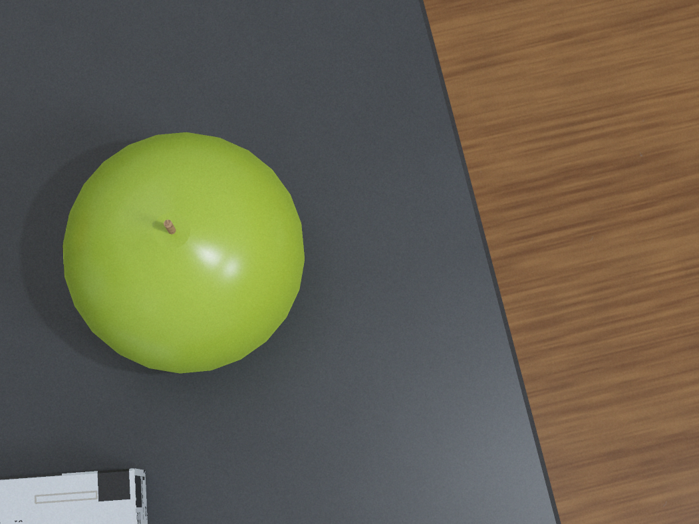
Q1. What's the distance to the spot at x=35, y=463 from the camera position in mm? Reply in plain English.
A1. Somewhere near 474 mm.

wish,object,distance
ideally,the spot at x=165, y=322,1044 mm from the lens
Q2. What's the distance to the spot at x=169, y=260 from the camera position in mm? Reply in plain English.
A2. Roughly 412 mm from the viewpoint.

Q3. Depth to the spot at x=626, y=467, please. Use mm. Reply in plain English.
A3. Its depth is about 1292 mm.

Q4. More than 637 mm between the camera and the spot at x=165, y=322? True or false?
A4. false

